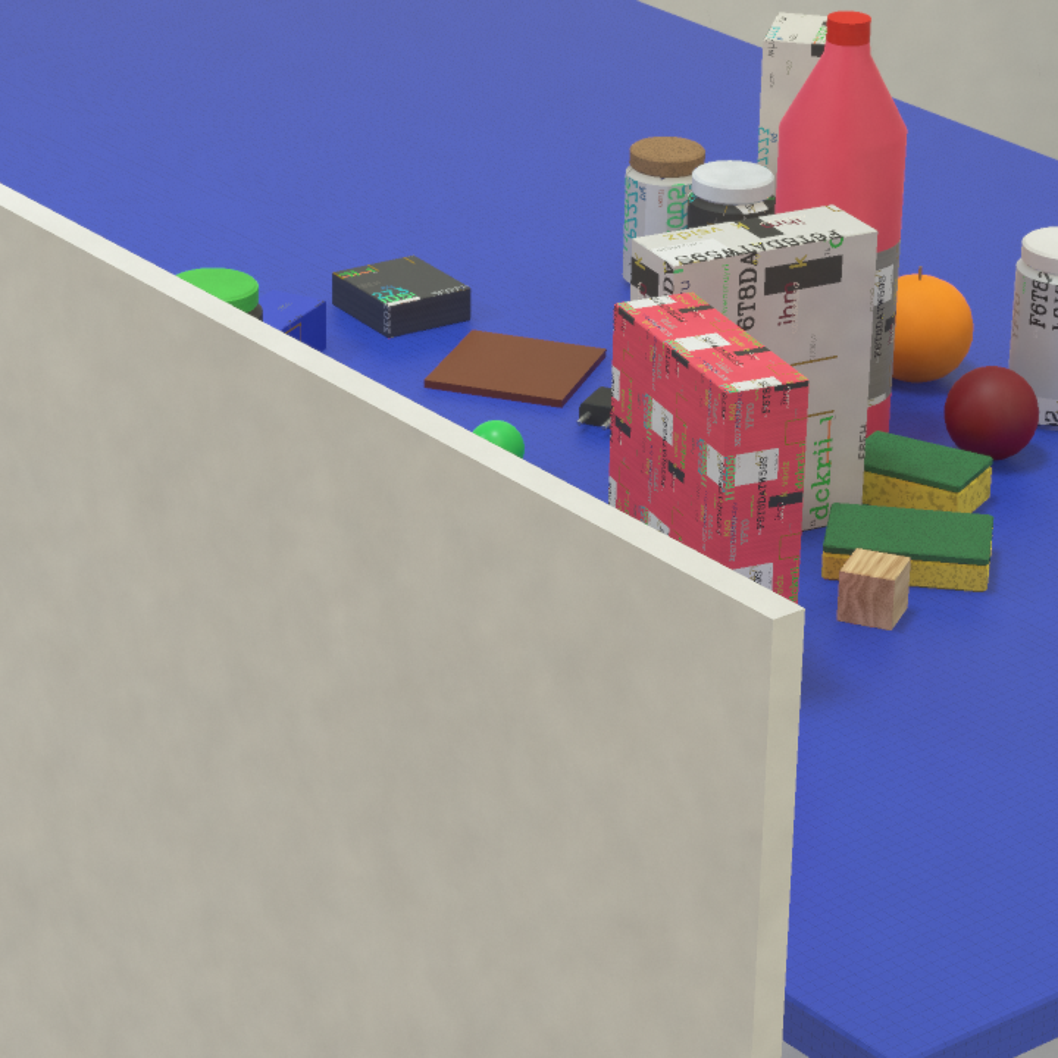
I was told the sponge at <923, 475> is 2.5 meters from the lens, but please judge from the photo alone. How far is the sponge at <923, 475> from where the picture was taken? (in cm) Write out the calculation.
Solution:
True size: about 8.7 cm
Endpoints: (865, 467), (991, 477)
Size in the image = sqrt((991 - 865)^2 + (477 - 467)^2) = 126 px
Focal length: about 3830 px
Depth = focal length * true size / size in the image = 3830 * 8.7 / 126 = 264.5 cm
